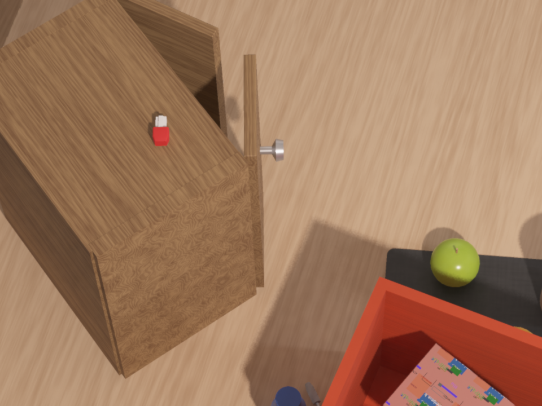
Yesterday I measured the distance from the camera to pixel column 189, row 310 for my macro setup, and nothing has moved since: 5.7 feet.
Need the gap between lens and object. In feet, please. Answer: 5.7
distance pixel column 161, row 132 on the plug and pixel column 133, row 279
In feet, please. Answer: 0.4
